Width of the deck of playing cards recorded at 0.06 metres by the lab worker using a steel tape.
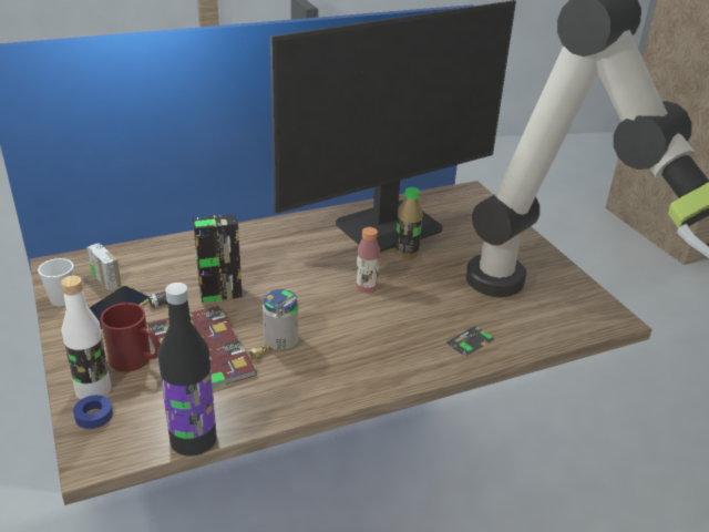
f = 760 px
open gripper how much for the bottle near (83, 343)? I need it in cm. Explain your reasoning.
Distance from the camera ≈ 124.9 cm
Opposite edges: (63, 340), (100, 333)
Apparent size = √((100 - 63)² + (340 - 333)²) = 38 px
Actual size = distance from the camera · apparent size / focal length = 124.9 · 38 / 760 = 6.2 cm
